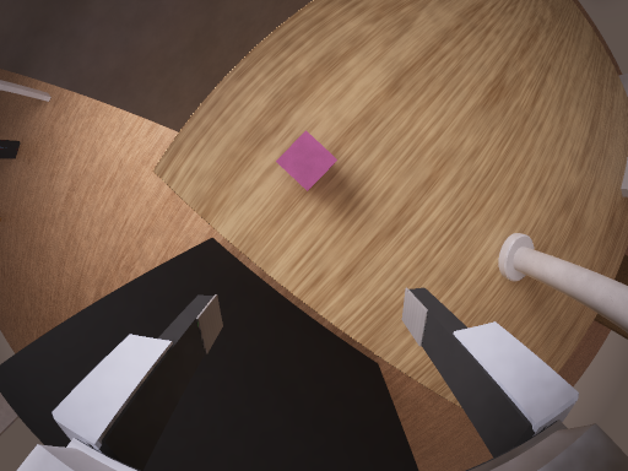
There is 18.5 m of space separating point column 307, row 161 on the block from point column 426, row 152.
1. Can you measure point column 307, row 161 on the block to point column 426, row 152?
About 18.5 cm, going by the photo. Is 18.5 m a typo?
